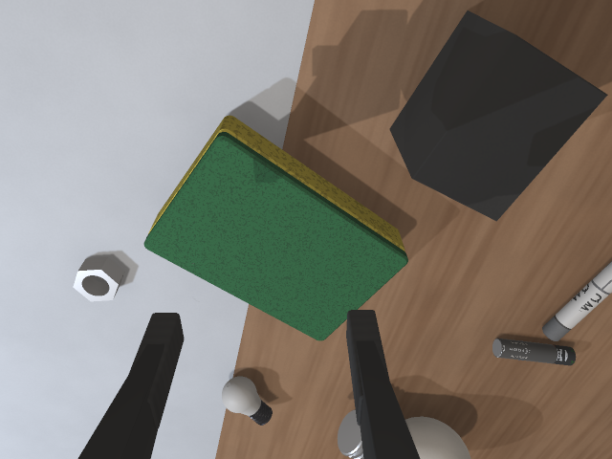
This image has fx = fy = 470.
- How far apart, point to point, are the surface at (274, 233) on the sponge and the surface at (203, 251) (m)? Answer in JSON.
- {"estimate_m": 0.032}
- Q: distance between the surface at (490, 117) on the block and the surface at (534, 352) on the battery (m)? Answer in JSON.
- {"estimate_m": 0.166}
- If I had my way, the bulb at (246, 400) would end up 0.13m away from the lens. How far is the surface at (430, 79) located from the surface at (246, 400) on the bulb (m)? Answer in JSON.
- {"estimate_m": 0.192}
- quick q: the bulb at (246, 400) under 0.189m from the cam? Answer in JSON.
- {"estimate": false}
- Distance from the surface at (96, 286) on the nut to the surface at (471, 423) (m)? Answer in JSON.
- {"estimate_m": 0.245}
